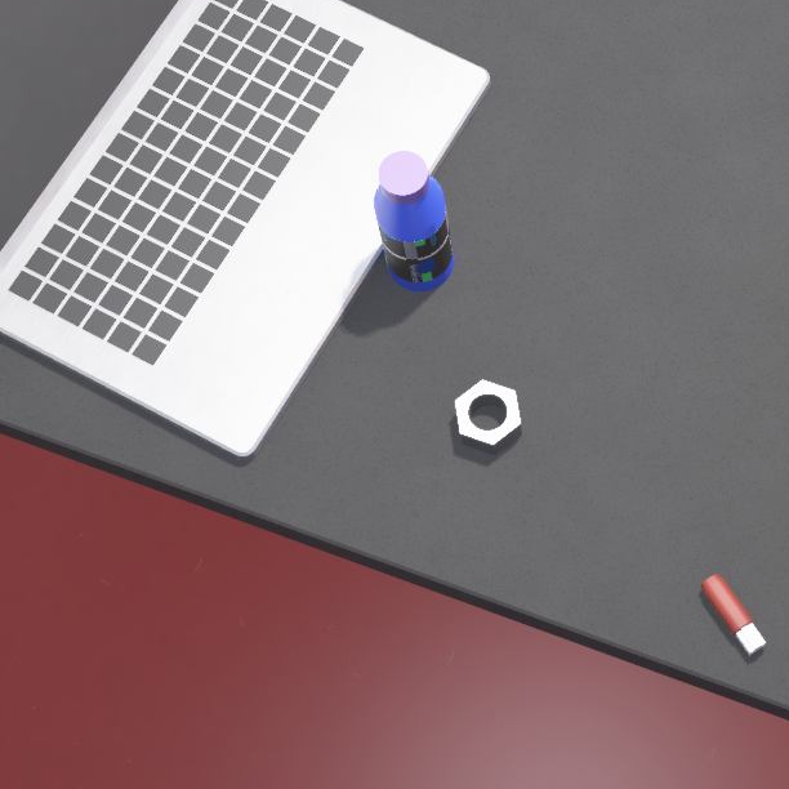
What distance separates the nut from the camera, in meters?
1.35 m.
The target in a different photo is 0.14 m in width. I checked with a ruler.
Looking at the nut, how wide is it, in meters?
0.04 m.
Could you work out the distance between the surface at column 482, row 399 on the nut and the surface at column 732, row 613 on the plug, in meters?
0.21 m.
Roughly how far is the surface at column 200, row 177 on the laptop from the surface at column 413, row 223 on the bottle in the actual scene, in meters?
0.19 m.
